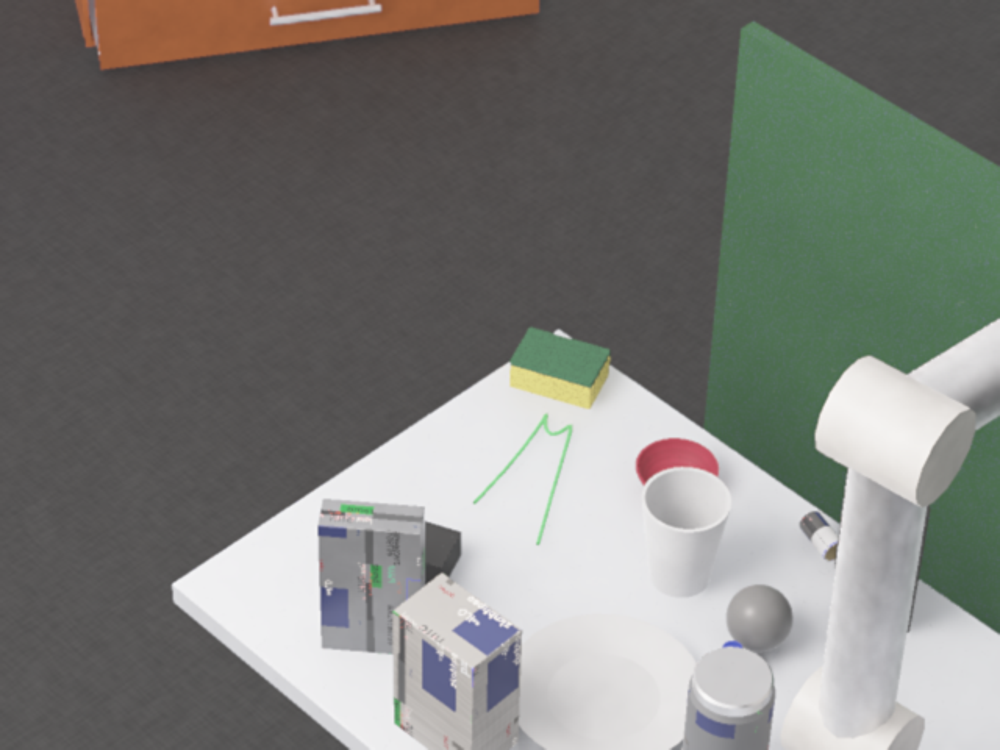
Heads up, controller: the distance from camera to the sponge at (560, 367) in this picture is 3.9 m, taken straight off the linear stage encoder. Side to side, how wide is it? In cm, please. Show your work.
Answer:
Distance from the camera = 390.0 cm, as given
Opposite edges: (551, 397), (567, 338)
Span in pixels = sqrt((567 - 551)**2 + (397 - 338)**2) = 61 px
Focal length ~ 3000 px
True span = distance from the camera * span in pixels / focal length = 390.0 * 61 / 3000 = 7.9 cm
